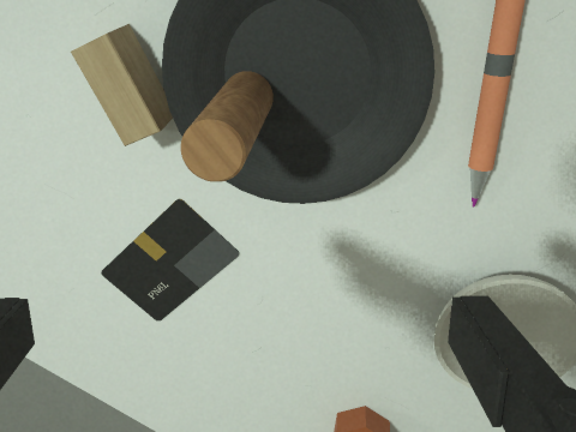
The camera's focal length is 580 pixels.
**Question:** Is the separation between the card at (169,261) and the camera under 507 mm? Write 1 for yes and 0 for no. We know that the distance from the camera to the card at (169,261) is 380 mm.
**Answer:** 1.

